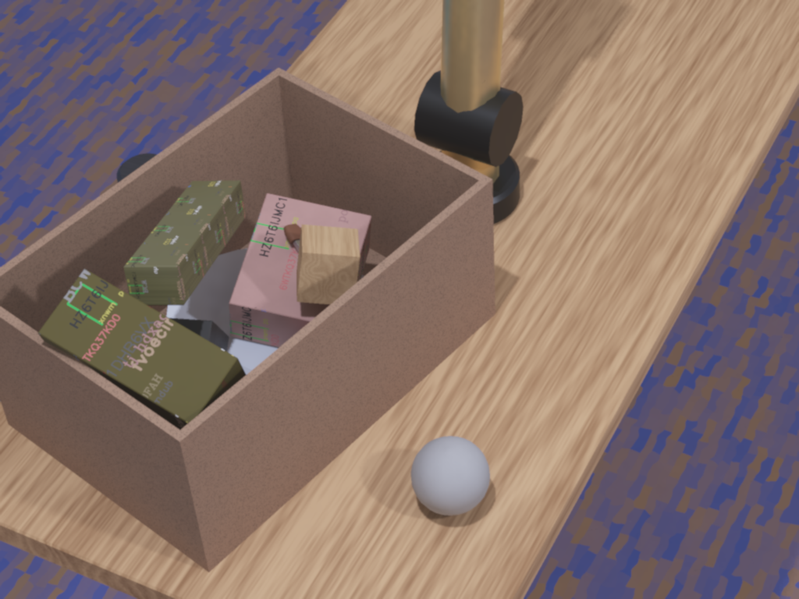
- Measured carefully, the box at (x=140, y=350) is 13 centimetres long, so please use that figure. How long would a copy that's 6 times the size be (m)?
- That comes to 0.78 metres.
